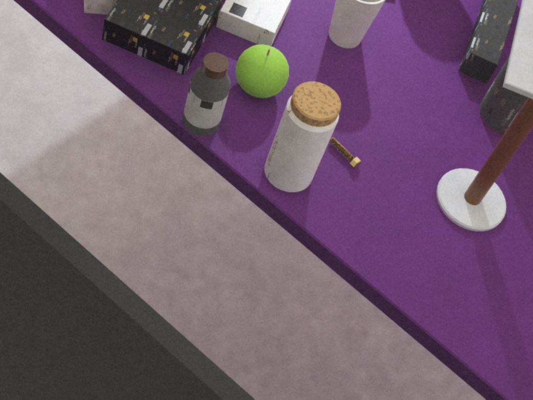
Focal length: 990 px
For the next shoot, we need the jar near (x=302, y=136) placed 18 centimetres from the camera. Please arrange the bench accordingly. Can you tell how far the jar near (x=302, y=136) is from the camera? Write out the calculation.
True span ≈ 5.9 cm
Endpoints: (279, 126), (326, 147)
Span in the image = √((326 − 279)² + (147 − 126)²) = 51 px
Depth = focal length × true span / span in the image = 990 × 5.9 / 51 = 114.5 cm
